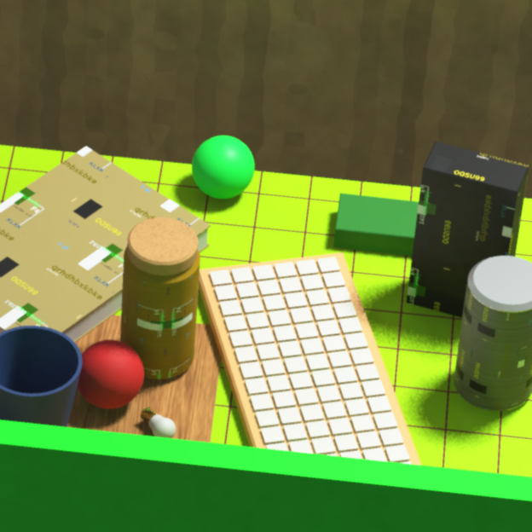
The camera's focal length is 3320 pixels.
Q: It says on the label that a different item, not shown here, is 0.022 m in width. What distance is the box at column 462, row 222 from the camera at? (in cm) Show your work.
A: Physical size: about 8.5 cm
Opposite edges: (416, 224), (517, 240)
Size in pixels = sqrt((517 - 416)^2 + (240 - 224)^2) = 102 px
Depth = focal length * physical size / size in pixels = 3320 * 8.5 / 102 = 276.7 cm
